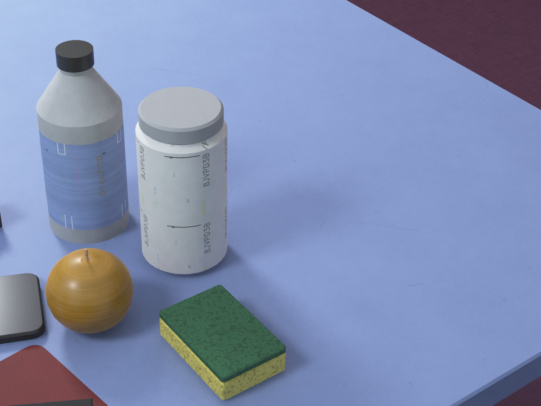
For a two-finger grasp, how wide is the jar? 7 cm
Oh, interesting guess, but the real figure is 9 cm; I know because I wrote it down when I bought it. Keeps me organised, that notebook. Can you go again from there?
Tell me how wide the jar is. 9 cm
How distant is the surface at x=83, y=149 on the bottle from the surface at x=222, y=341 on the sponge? 26 cm
